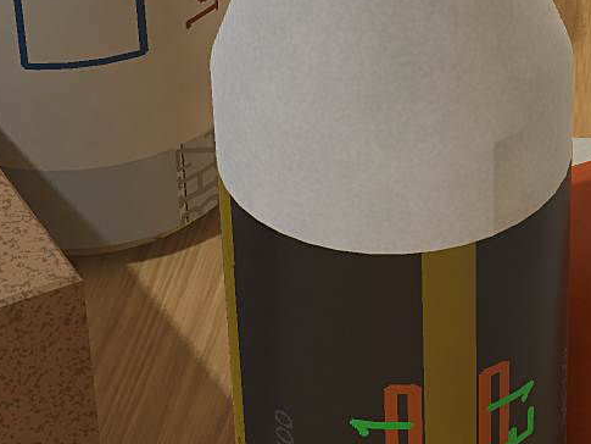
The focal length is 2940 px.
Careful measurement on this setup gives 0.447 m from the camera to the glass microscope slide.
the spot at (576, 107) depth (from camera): 0.586 m
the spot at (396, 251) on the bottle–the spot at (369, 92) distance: 0.024 m
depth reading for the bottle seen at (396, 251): 0.395 m
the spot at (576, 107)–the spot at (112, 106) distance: 0.107 m
